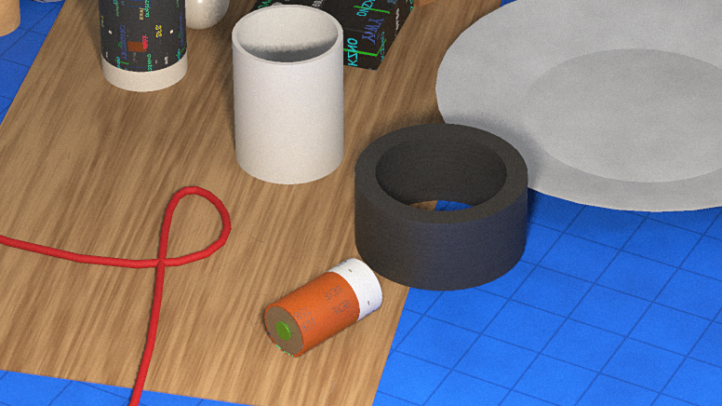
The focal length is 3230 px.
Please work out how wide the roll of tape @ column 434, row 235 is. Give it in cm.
roughly 10 cm
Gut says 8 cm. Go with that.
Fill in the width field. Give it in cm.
roughly 10 cm
